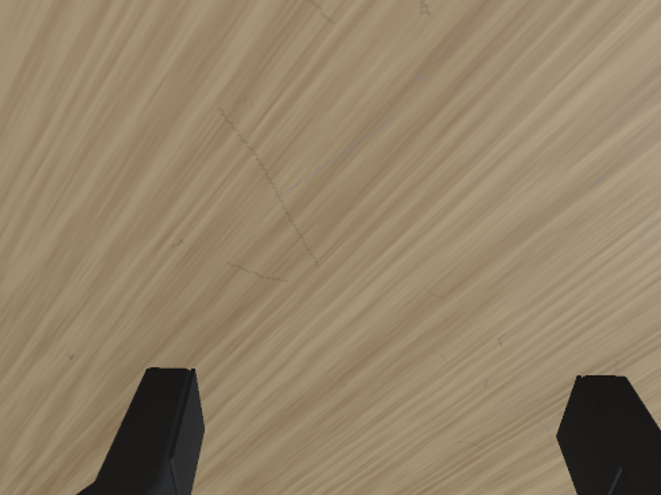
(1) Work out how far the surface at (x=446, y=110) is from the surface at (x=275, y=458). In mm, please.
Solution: 79
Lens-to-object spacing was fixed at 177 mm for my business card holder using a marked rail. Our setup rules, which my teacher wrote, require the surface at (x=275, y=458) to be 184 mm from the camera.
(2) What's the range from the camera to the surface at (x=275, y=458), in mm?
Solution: 120
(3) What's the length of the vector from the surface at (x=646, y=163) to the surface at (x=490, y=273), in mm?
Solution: 26
